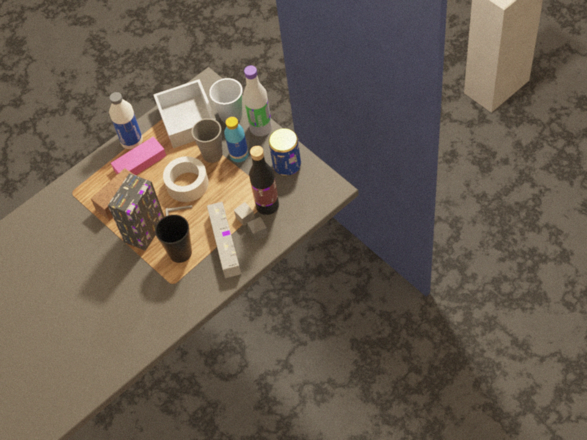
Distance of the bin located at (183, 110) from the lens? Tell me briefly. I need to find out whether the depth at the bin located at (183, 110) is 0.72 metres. Approximately 2.74 metres.
